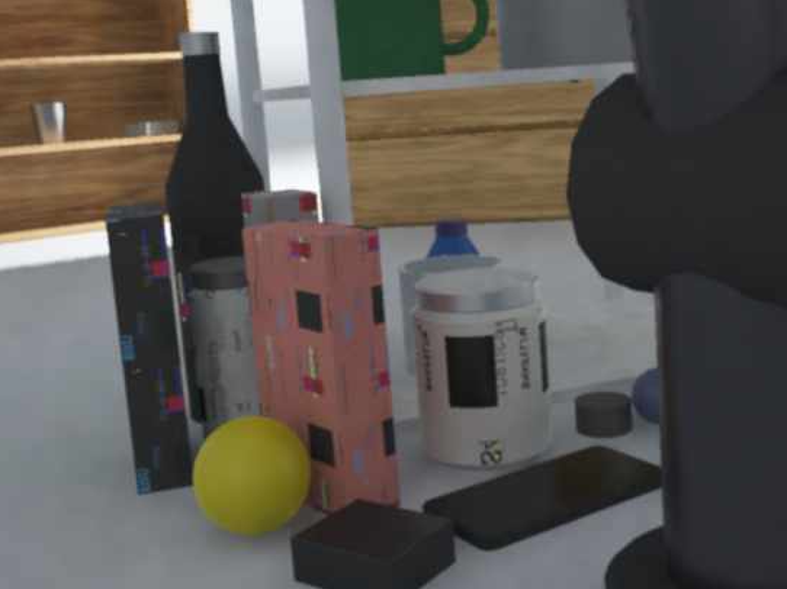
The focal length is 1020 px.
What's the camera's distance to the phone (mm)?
593 mm

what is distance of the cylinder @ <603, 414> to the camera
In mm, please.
703 mm

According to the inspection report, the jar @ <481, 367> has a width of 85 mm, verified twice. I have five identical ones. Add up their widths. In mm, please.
425 mm

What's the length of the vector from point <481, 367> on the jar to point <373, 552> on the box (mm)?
172 mm

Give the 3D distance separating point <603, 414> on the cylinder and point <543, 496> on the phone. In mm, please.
125 mm

